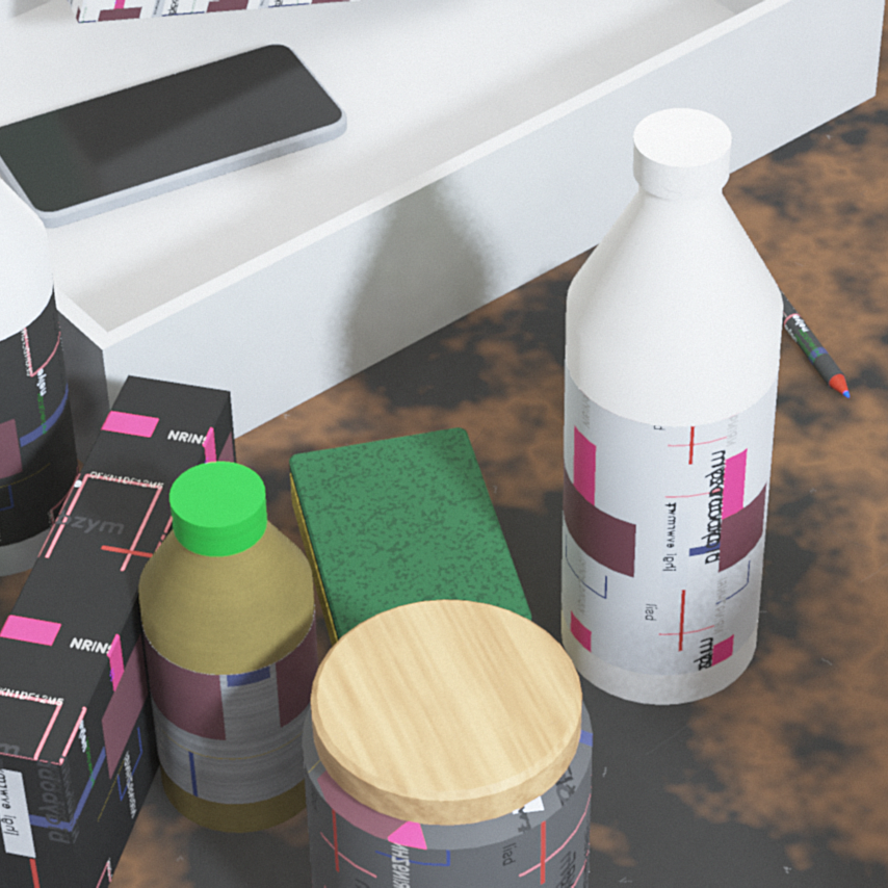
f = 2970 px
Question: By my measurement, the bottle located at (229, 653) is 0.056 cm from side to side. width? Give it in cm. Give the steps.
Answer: 0.056 cm can't be right, so I'll go by the picture.
Depth ≈ 96.4 cm
Opposite edges: (145, 653), (316, 640)
Size in the image = √((316 − 145)² + (653 − 640)²) = 171 px
Actual size = depth × size in the image / focal length = 96.4 × 171 / 2970 = 5.6 cm
